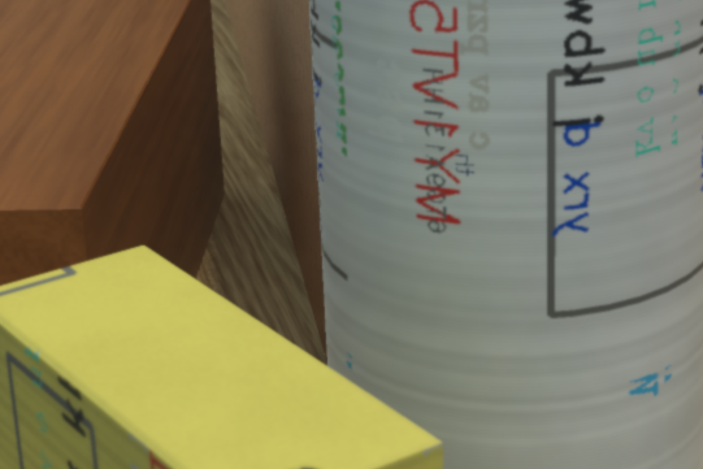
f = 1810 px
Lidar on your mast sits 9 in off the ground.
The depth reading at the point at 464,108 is 11 in.
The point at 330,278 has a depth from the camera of 12 in.
